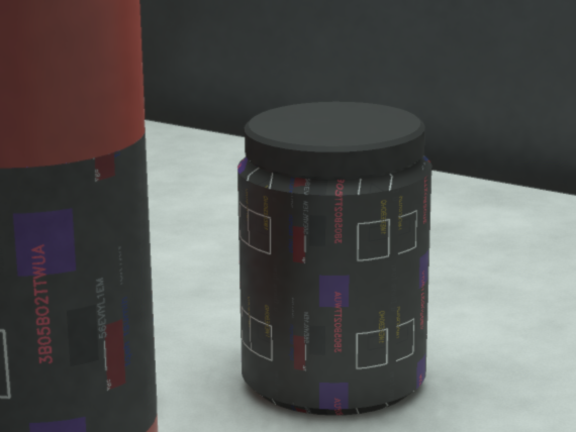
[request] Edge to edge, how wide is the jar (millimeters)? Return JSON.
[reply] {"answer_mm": 85}
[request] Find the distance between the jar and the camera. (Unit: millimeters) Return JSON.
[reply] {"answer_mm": 672}
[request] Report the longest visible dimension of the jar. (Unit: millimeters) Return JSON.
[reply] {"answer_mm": 145}
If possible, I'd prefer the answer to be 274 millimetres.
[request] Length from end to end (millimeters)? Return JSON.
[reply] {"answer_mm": 145}
